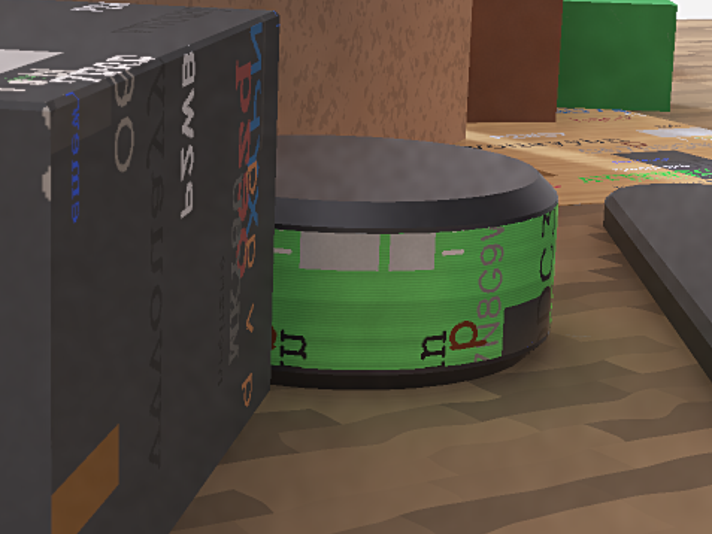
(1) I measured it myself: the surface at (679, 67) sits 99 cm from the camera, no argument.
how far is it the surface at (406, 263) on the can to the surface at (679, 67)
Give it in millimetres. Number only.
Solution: 656
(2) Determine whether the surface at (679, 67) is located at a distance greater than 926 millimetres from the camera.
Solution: yes
